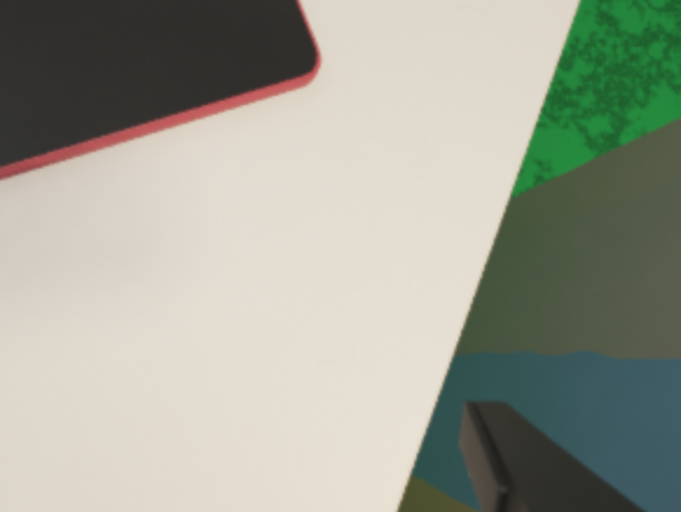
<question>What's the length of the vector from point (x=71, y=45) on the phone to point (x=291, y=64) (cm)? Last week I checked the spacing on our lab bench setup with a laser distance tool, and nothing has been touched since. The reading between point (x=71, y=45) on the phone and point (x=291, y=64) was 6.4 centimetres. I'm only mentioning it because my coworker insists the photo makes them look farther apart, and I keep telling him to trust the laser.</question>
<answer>6.4</answer>
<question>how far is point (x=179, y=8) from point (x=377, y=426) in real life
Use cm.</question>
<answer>13.9</answer>
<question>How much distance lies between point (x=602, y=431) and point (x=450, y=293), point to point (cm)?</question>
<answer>34.3</answer>
